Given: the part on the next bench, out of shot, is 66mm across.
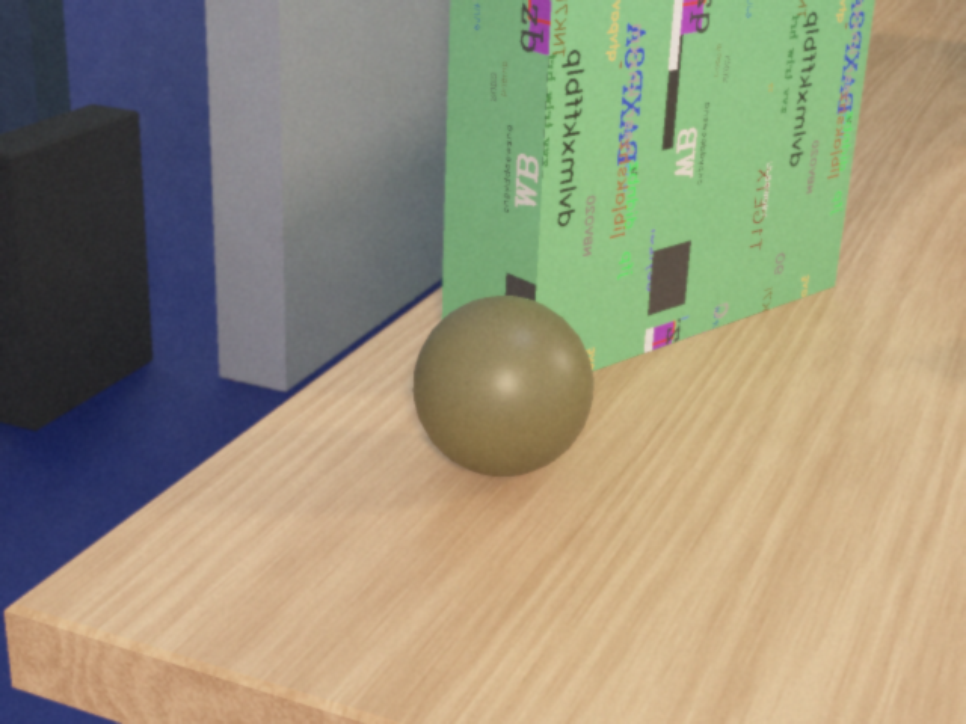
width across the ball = 58mm.
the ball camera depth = 469mm.
